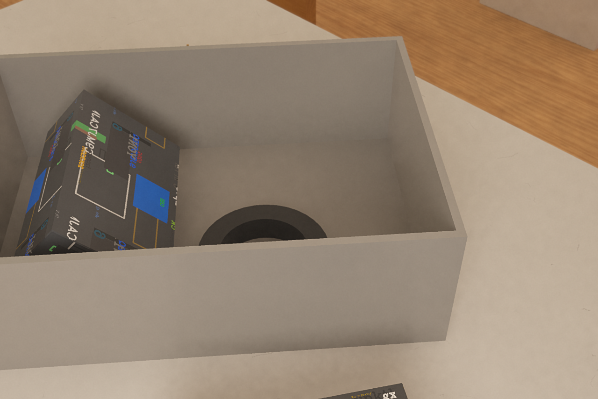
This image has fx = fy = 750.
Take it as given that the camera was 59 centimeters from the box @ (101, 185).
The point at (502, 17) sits 254 centimeters from the camera.
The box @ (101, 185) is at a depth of 59 centimeters.
